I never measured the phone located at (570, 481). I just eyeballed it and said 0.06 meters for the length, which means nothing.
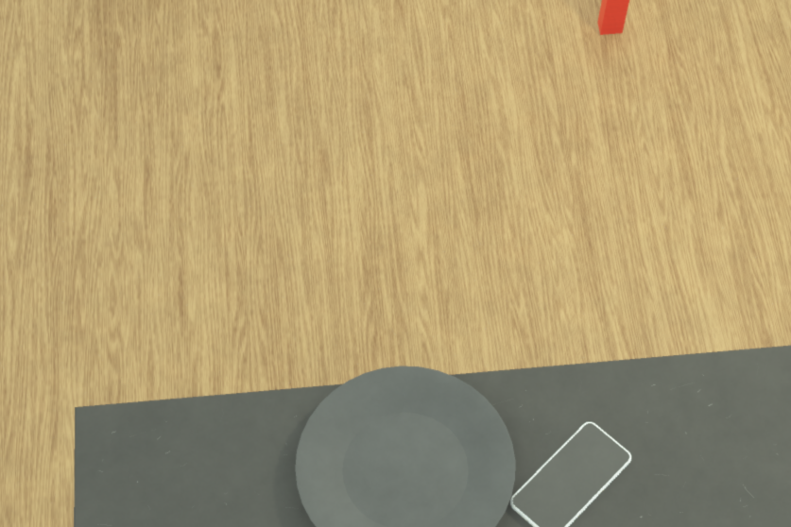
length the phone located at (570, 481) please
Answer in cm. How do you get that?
Depth ≈ 158.4 cm
Endpoints: (529, 522), (612, 438)
Apparent span = √((612 − 529)² + (522 − 438)²) = 118 px
Focal length ≈ 1330 px
Real span = depth × apparent span / focal length = 158.4 × 118 / 1330 = 14.1 cm
